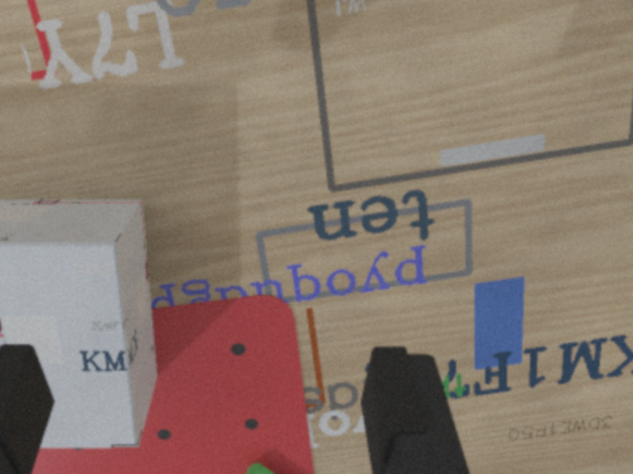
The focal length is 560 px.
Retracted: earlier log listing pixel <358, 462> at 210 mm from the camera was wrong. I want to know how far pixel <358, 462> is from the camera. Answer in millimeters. 235
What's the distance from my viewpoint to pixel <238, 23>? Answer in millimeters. 169
